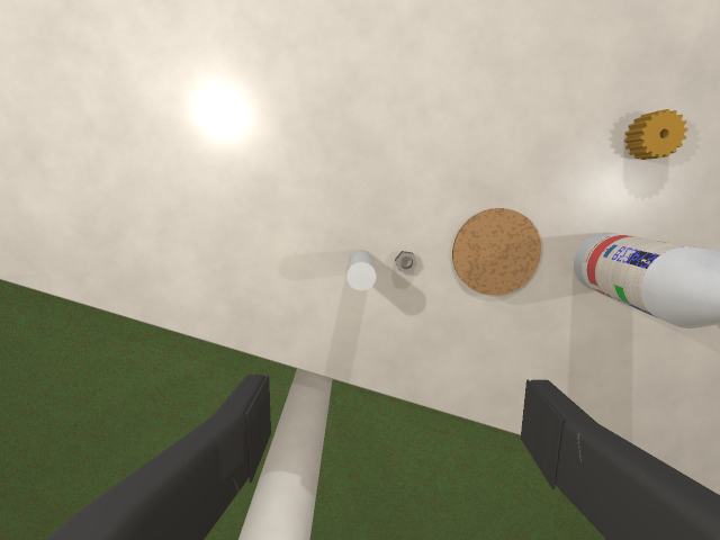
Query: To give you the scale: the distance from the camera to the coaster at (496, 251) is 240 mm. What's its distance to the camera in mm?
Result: 240
